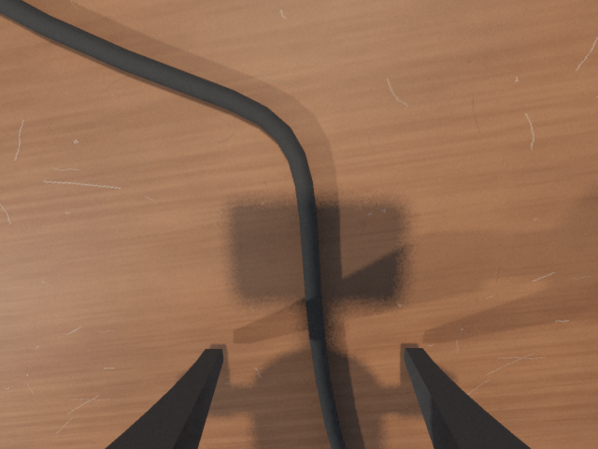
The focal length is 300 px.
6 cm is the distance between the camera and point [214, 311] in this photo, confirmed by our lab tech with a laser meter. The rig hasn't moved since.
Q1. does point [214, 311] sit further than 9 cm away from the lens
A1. no

